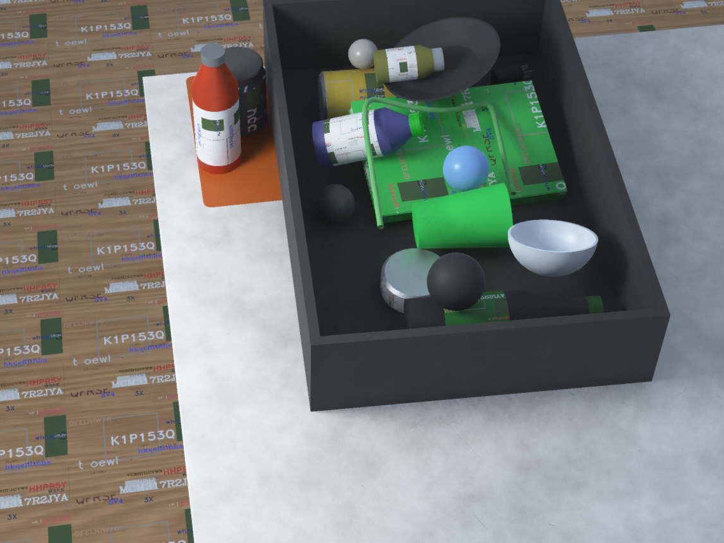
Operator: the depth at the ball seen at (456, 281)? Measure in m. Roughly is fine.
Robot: About 1.7 meters.
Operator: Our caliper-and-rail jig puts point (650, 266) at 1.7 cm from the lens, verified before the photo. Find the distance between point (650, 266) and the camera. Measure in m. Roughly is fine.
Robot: It looks closer to 1.7 meters, so I'd double-check that 1.7 cm.
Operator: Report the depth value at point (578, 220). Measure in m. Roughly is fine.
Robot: Its depth is about 1.9 meters.
